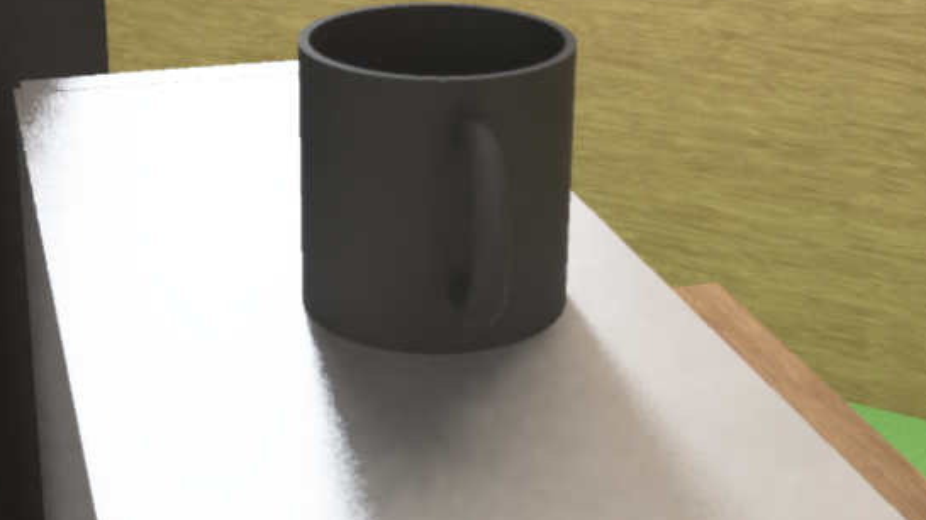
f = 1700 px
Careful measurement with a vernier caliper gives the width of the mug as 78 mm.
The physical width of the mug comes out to 78 mm.
